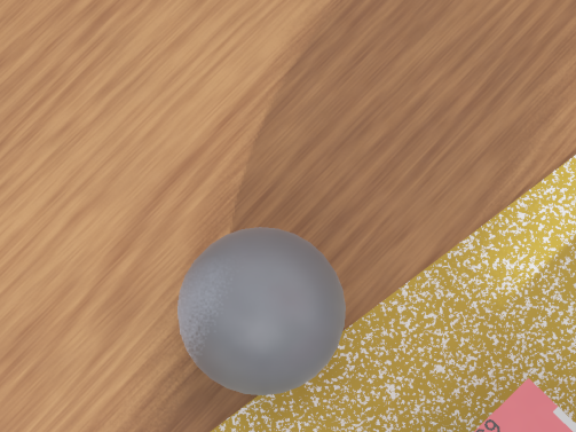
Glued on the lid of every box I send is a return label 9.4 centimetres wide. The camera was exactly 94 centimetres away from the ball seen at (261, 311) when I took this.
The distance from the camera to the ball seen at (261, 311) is 94 centimetres.
